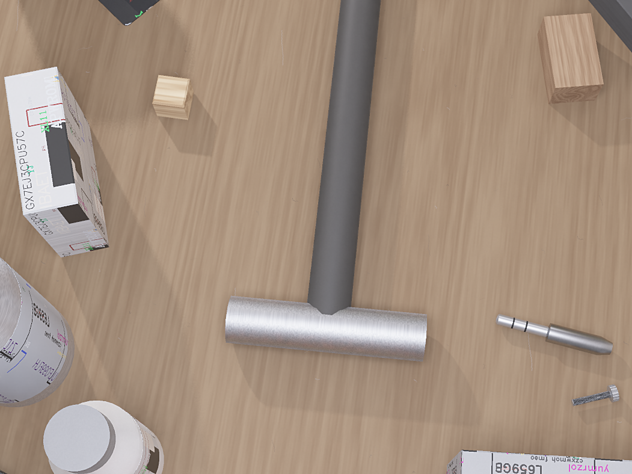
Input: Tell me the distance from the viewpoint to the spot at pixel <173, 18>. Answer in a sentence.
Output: The z-distance from the camera to the spot at pixel <173, 18> is 654 mm.
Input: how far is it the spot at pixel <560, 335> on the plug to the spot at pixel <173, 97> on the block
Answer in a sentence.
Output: Measured in 3D, the distance from the spot at pixel <560, 335> on the plug to the spot at pixel <173, 97> on the block is 265 mm.
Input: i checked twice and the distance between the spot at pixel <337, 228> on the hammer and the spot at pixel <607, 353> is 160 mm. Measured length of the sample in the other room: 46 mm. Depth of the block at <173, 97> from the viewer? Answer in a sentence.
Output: The block at <173, 97> has a depth from the camera of 589 mm.
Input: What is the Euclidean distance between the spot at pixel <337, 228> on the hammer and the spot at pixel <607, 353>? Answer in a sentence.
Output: From the spot at pixel <337, 228> on the hammer to the spot at pixel <607, 353> it is 160 mm.
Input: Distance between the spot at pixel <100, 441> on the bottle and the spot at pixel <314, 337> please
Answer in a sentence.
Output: In the real scene, the spot at pixel <100, 441> on the bottle and the spot at pixel <314, 337> are separated by 135 mm, point to point.
